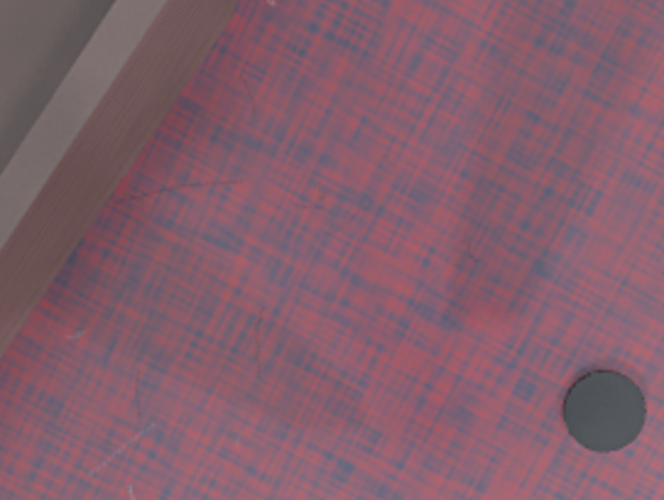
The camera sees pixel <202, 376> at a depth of 7.6 inches.
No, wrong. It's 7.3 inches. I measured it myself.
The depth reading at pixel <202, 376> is 7.3 inches.
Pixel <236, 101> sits 7.1 inches from the camera.
